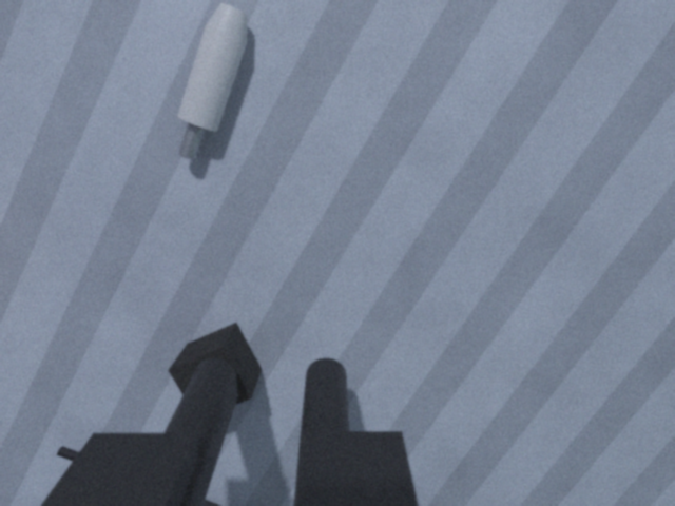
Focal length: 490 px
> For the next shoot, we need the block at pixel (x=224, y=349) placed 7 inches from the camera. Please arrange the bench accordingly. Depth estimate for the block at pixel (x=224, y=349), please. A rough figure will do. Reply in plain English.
6 inches, roughly.
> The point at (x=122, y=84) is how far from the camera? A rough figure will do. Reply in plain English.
6 inches.
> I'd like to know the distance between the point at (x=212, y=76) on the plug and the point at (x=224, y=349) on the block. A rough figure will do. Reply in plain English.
I get 3 inches.
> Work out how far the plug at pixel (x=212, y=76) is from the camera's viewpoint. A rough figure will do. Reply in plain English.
Roughly 6 inches from the viewpoint.
